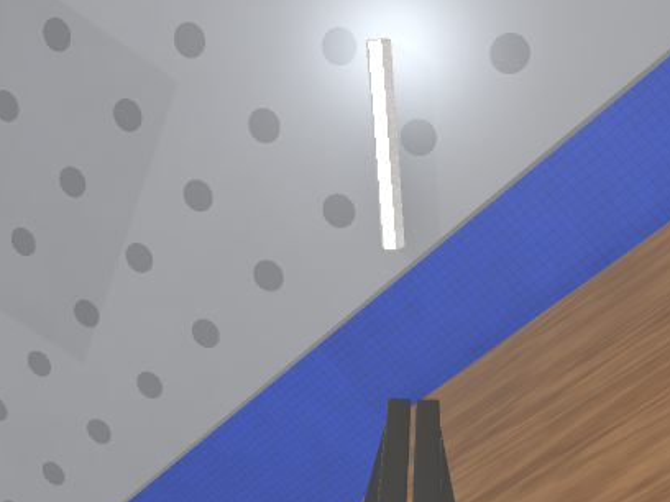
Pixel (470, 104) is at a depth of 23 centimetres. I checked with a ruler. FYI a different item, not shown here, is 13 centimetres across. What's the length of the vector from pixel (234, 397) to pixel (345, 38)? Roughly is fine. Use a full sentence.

A straight line from pixel (234, 397) to pixel (345, 38) would be 19 centimetres long.

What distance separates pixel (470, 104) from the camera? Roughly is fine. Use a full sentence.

The camera depth at pixel (470, 104) is 23 centimetres.

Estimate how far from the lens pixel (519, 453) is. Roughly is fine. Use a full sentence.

Along the camera's viewing axis, pixel (519, 453) is 67 centimetres out.

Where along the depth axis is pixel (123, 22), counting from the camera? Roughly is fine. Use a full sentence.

The camera depth at pixel (123, 22) is 28 centimetres.

